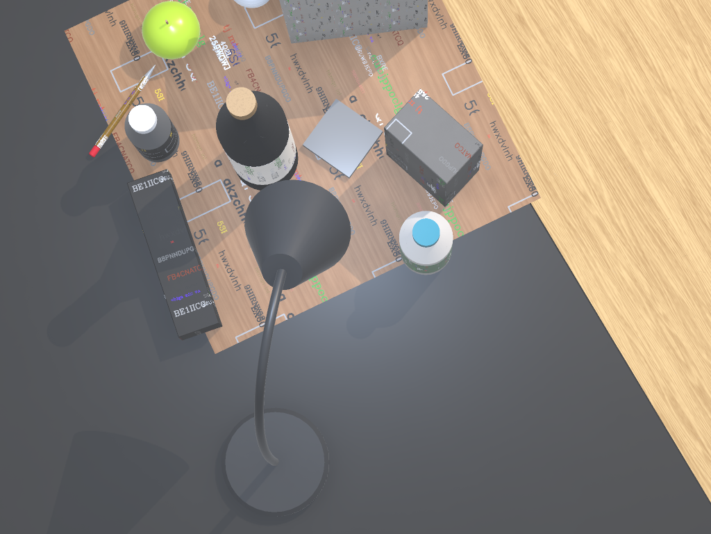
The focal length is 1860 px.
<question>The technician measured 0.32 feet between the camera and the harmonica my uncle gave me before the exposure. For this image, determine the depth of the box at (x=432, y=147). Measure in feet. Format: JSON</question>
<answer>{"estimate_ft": 6.6}</answer>
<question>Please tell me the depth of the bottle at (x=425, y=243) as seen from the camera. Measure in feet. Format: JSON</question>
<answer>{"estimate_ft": 6.6}</answer>
